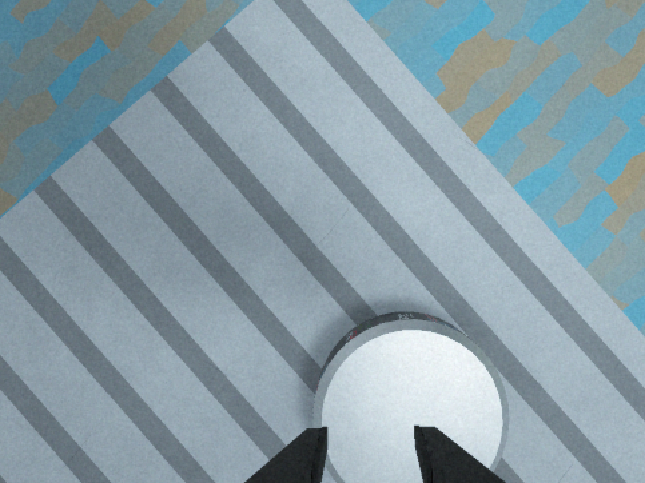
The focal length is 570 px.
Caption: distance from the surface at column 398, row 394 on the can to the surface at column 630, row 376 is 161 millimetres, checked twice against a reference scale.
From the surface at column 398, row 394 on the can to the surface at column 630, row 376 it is 161 millimetres.
